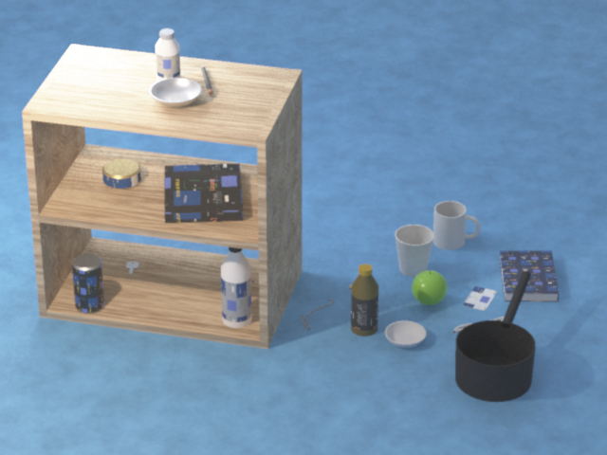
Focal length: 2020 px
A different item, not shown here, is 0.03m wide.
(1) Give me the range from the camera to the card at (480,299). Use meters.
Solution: 4.61m.
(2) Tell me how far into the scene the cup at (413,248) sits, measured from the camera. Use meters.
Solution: 4.64m.
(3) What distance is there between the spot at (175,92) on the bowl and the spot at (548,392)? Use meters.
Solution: 1.02m.
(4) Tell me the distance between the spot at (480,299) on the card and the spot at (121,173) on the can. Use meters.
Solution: 0.86m.
